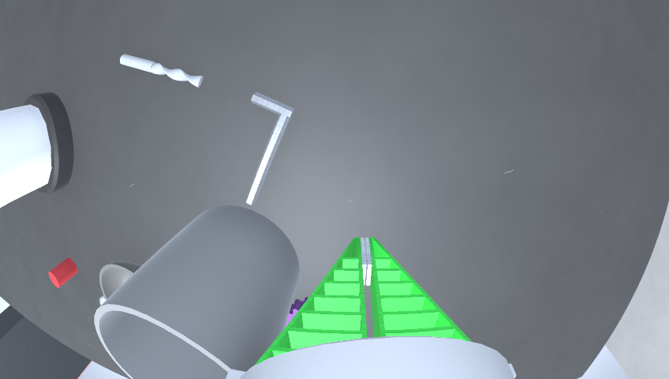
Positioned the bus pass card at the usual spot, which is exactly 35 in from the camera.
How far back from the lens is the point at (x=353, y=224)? 6.2 in
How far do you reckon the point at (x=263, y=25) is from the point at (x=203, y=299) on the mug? 5.1 in
